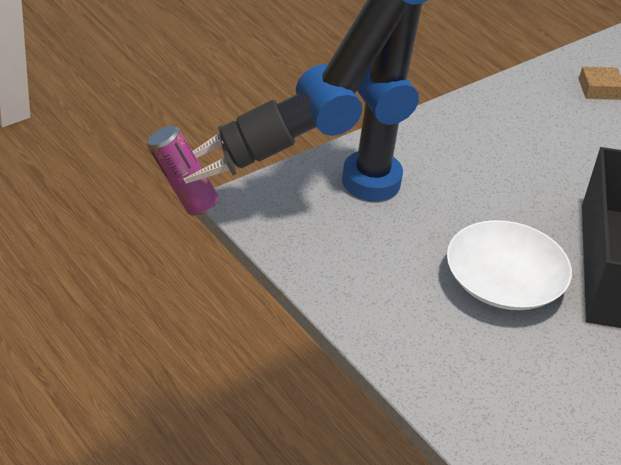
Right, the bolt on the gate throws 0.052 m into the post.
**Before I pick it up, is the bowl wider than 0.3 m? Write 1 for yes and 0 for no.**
0

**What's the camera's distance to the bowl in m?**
That's 1.9 m.

